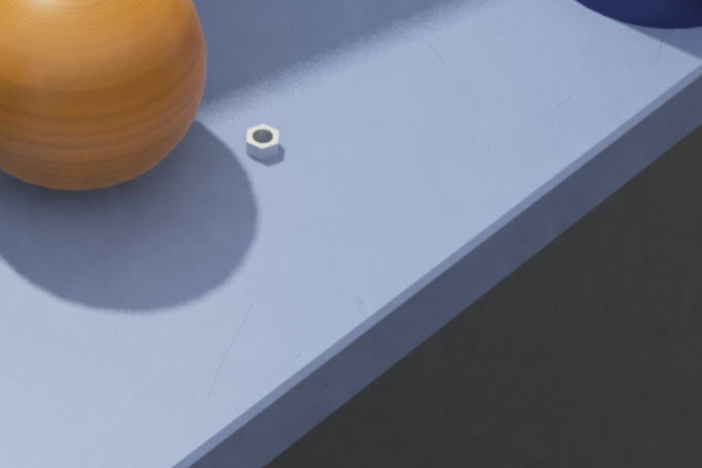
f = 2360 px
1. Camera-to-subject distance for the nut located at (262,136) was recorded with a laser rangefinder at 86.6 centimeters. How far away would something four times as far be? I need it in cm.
346.4 centimeters
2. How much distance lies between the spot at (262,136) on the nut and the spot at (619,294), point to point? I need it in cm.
103.4 centimeters
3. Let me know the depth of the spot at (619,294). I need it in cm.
186.7 centimeters
